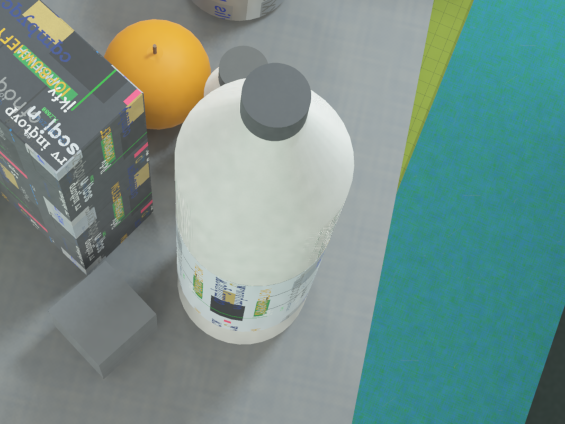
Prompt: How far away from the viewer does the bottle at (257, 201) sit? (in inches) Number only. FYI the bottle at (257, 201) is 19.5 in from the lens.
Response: 19.5

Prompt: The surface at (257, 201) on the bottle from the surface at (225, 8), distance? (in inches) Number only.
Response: 11.4

